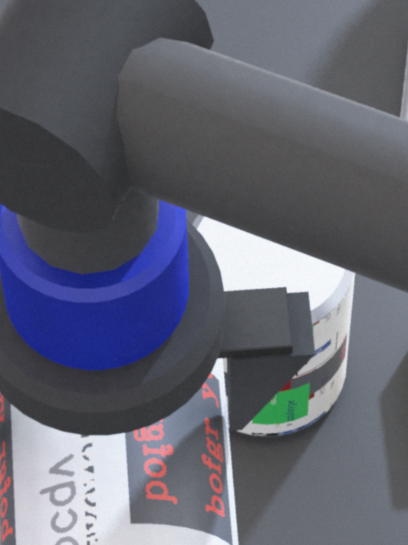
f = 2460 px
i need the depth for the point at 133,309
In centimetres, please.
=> 74.2 cm
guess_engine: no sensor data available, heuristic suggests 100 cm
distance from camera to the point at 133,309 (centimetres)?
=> 74.2 cm
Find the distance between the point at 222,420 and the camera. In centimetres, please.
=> 87.9 cm
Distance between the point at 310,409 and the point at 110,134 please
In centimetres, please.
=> 47.7 cm
